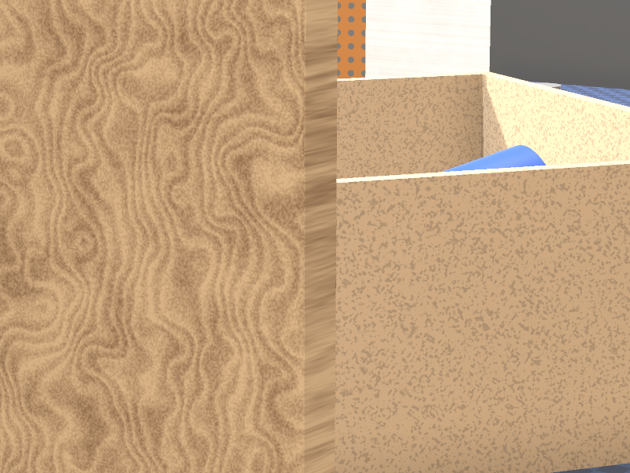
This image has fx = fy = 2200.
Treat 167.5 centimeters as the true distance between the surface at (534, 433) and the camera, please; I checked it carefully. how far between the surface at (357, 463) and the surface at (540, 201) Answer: Straight line: 23.7 centimeters.
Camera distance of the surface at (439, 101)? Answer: It's 219.4 centimeters away.
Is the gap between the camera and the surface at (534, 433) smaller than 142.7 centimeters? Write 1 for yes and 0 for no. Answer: 0
